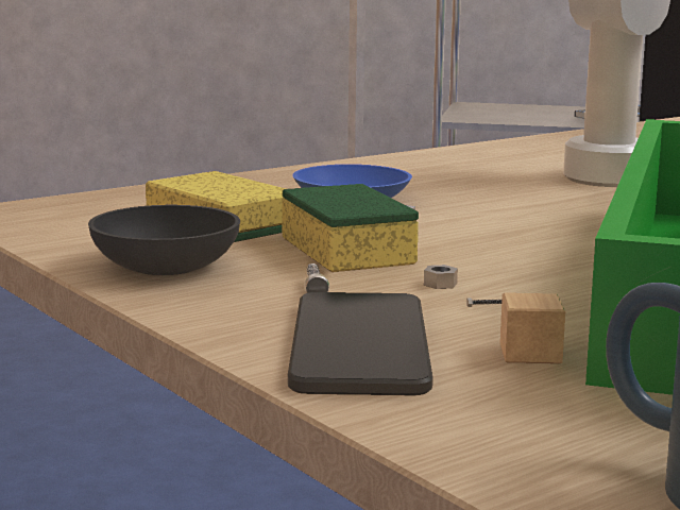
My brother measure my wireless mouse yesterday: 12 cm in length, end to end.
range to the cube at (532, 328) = 63 cm
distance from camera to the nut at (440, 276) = 76.2 cm
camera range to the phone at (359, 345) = 63.4 cm
